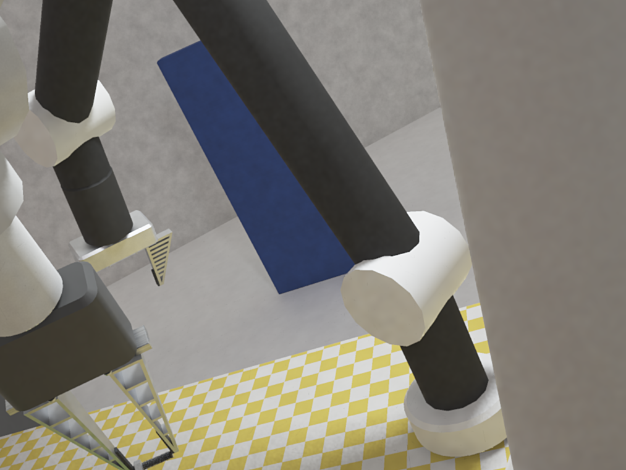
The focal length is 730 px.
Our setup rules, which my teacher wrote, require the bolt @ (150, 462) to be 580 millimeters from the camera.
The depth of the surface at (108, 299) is 397 millimeters.
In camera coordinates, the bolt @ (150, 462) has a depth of 504 millimeters.
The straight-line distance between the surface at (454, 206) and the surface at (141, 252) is 1531 millimeters.
